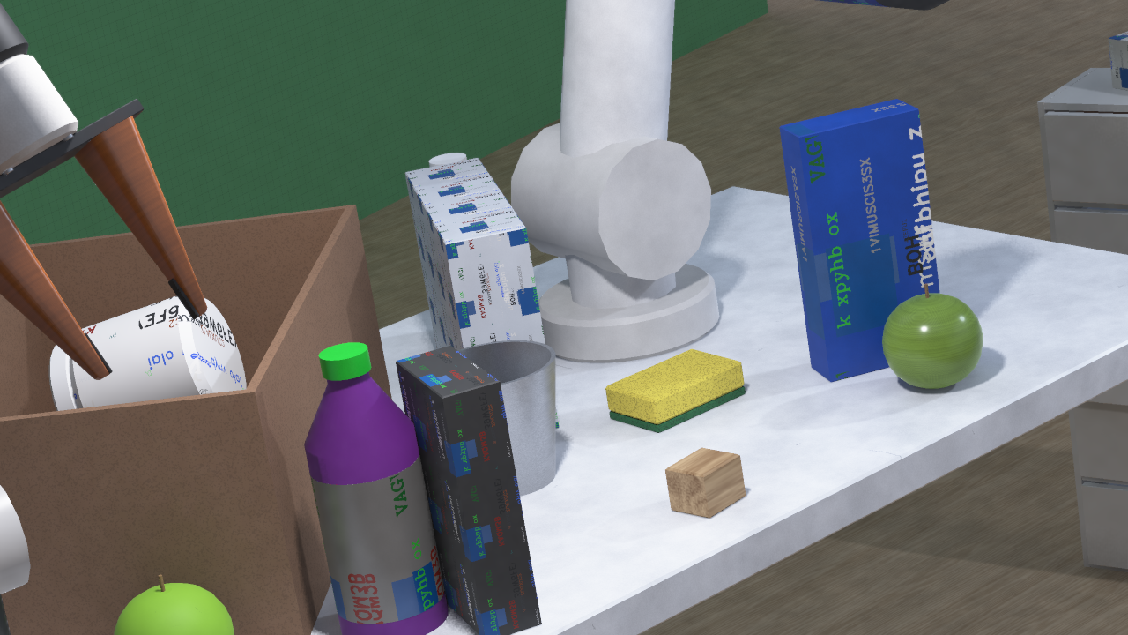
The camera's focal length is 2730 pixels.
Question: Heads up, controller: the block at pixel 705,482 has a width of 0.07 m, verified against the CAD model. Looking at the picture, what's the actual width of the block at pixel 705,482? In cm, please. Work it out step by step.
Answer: Real span = 7.0 cm, as given
No estimate is needed, so the answer is 7.0 cm.
